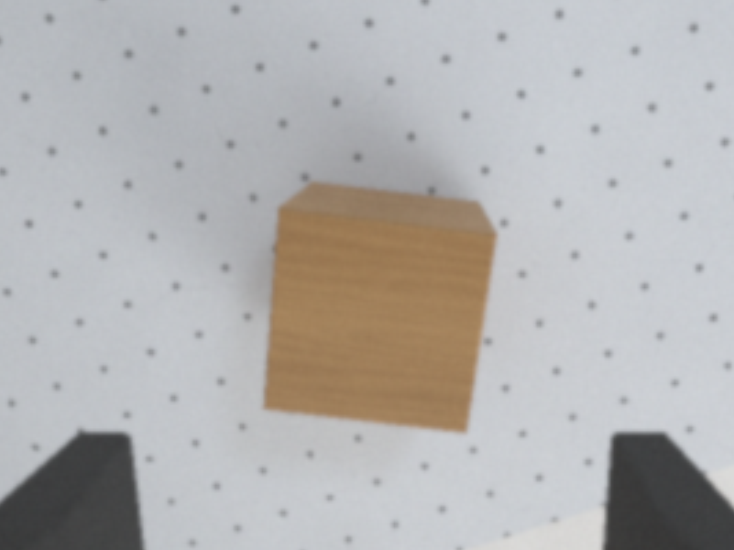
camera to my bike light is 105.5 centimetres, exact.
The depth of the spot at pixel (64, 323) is 24.5 centimetres.
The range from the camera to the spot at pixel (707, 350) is 22.7 centimetres.
